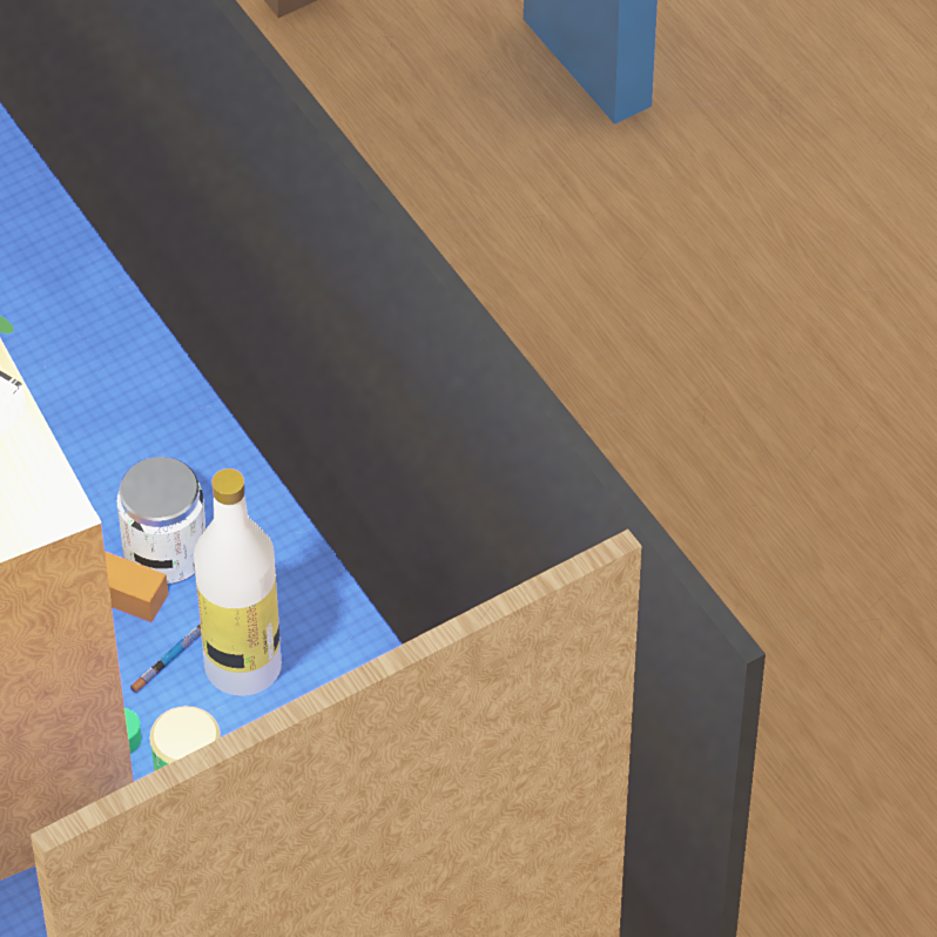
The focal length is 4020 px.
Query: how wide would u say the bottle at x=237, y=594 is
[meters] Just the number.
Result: 0.08
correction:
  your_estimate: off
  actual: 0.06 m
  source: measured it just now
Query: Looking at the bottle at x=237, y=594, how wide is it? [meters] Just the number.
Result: 0.06
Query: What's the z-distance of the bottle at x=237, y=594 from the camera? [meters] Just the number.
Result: 3.01
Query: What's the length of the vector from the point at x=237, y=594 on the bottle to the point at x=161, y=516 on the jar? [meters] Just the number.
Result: 0.14
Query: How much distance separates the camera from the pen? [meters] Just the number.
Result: 3.13
